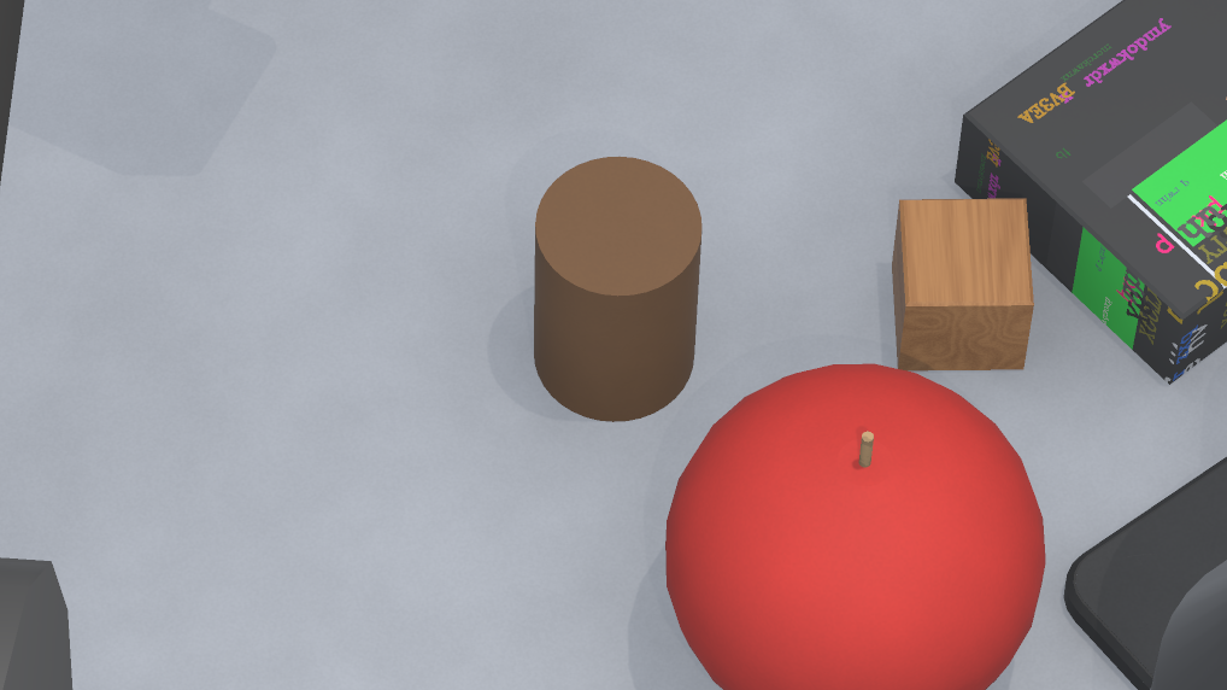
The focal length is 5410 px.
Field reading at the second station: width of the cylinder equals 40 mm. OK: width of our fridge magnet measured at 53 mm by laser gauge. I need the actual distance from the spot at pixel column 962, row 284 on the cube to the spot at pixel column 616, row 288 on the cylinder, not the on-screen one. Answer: 93 mm
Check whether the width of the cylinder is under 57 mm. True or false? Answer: true
